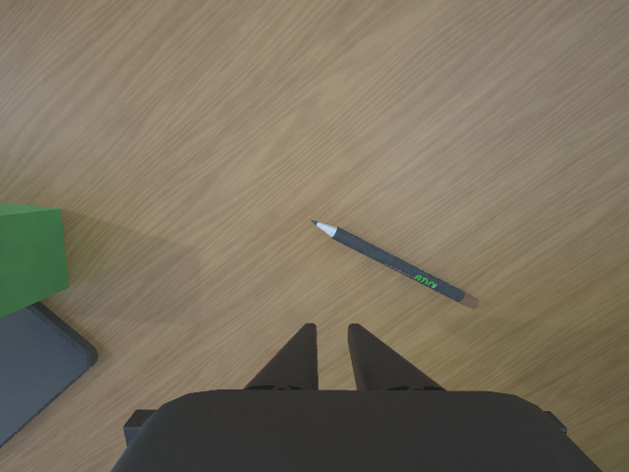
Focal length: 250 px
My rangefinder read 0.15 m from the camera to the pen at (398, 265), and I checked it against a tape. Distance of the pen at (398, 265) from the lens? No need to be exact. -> 0.15 m
